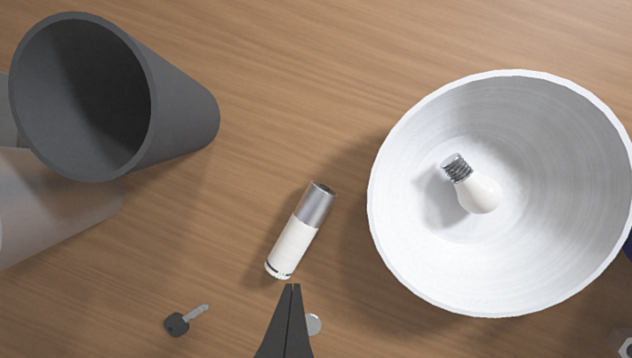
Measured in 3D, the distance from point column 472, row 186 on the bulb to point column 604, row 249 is 7.4 centimetres.
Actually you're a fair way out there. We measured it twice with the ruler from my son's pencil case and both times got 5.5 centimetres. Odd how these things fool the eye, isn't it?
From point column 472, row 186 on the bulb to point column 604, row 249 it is 5.5 centimetres.
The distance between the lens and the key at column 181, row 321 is 17.1 centimetres.
